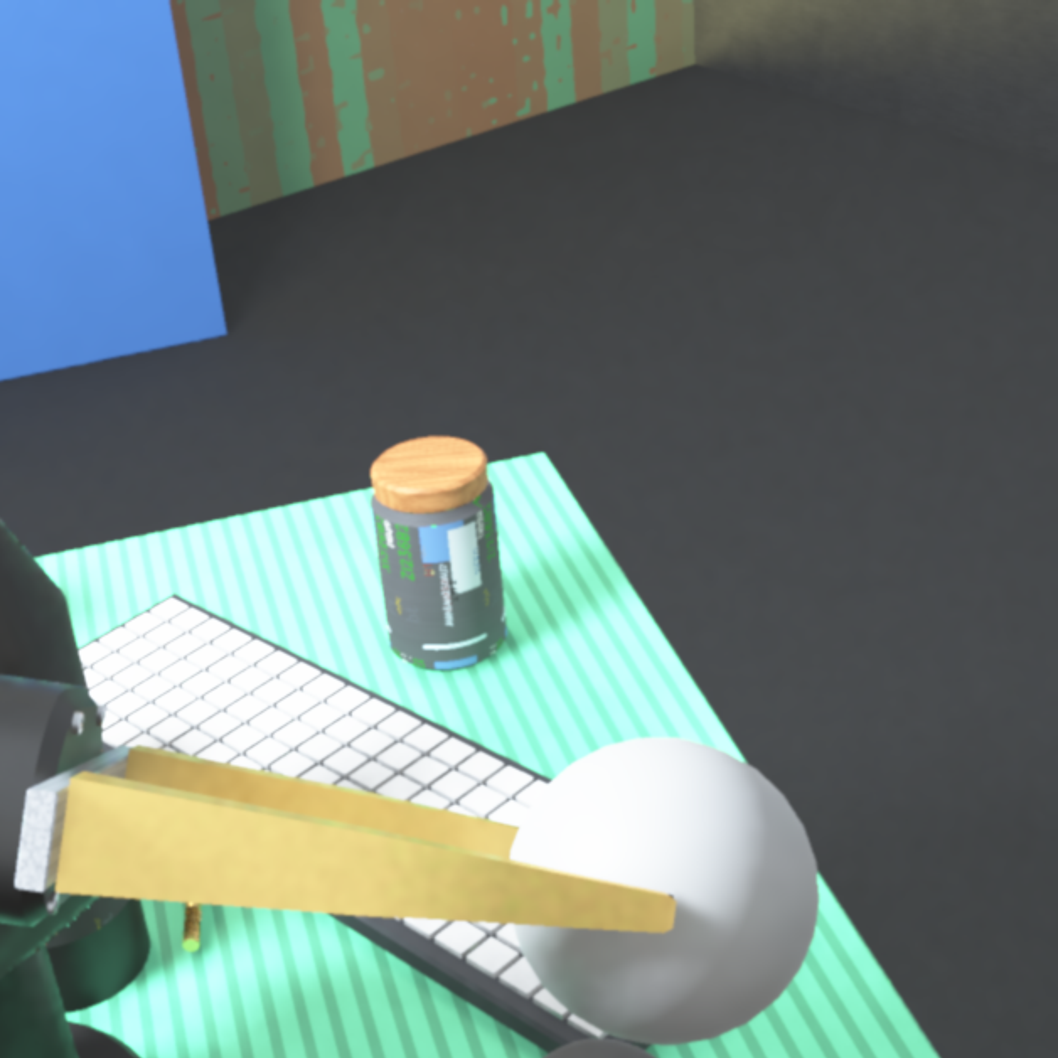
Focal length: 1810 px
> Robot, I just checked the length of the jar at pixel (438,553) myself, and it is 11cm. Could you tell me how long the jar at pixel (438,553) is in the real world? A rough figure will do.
11cm.
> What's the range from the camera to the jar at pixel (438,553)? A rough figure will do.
83cm.
